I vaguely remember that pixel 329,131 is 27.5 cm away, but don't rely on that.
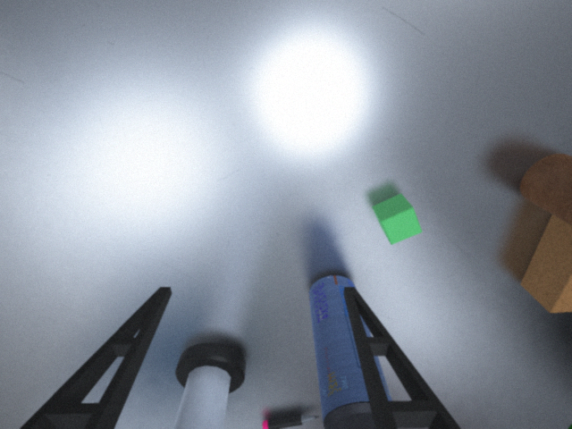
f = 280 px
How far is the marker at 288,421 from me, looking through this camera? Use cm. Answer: 44 cm or so.
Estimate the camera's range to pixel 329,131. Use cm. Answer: About 22.6 cm.
